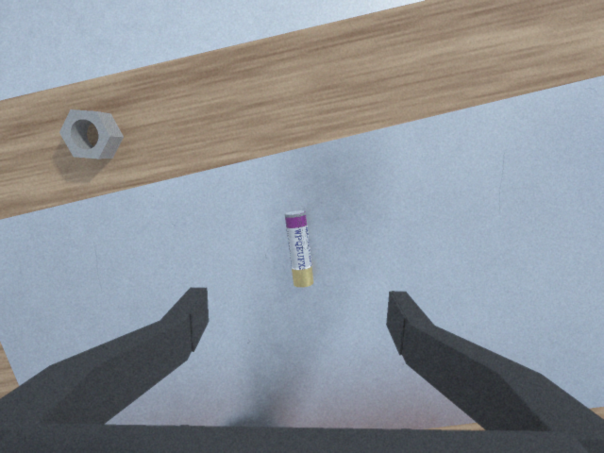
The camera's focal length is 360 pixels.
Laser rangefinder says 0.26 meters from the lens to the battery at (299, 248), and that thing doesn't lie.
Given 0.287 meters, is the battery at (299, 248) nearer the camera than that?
yes
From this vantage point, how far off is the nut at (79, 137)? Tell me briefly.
0.265 meters from the camera.
